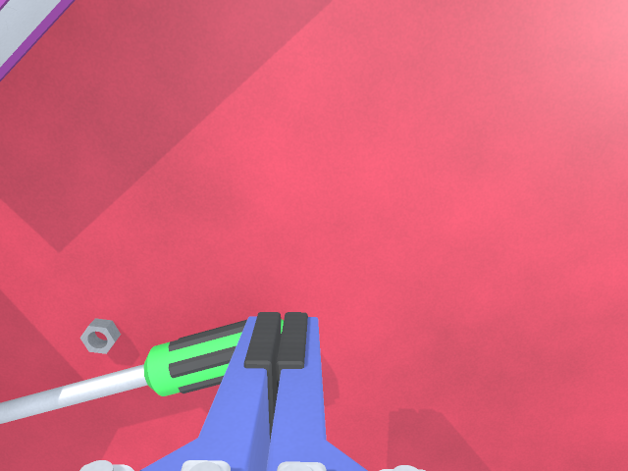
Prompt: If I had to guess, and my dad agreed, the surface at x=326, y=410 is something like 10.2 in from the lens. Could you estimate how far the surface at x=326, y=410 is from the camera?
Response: It's 6.5 in away.

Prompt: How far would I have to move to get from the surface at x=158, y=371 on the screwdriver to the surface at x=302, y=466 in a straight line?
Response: I get 3.5 in.

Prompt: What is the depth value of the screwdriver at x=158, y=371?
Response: Close to 5.6 in.

